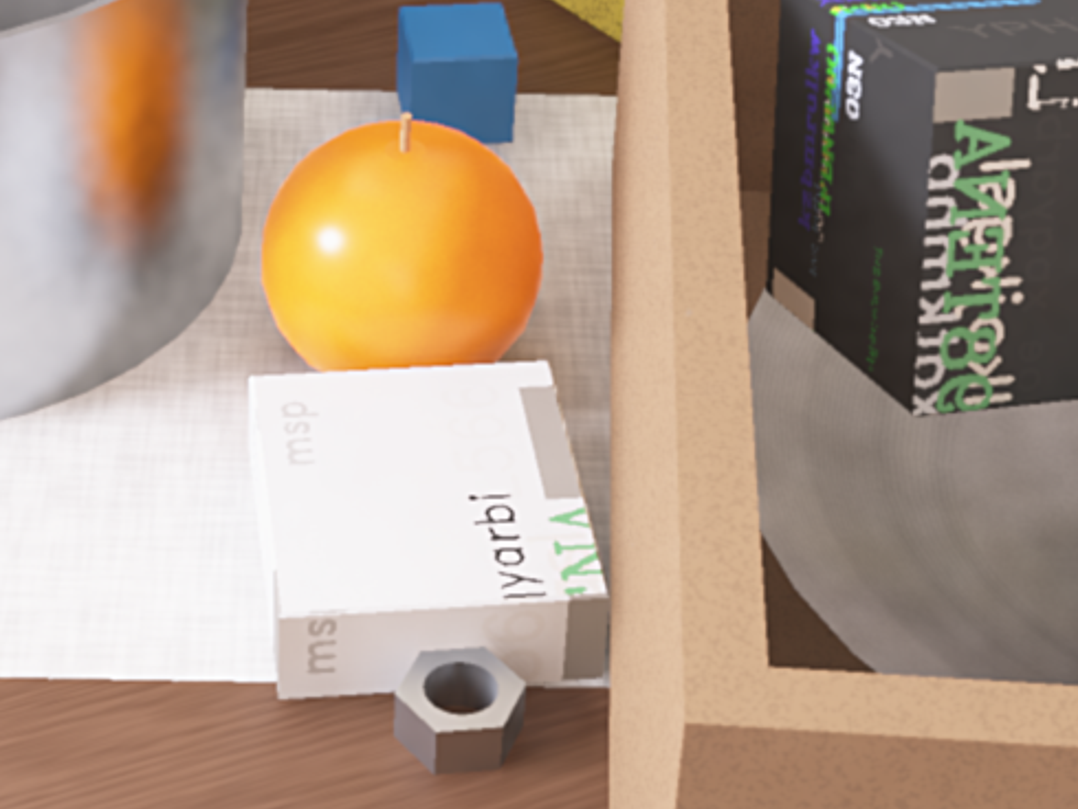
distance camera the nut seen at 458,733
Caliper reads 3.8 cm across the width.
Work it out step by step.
Physical span = 3.8 cm (given)
Edges: (394, 710), (522, 710)
Apparent span = 522 - 394 = 128 px
Focal length ~ 2900 px
Distance from the camera = focal length * physical span / apparent span = 2900 * 3.8 / 128 = 86.1 cm
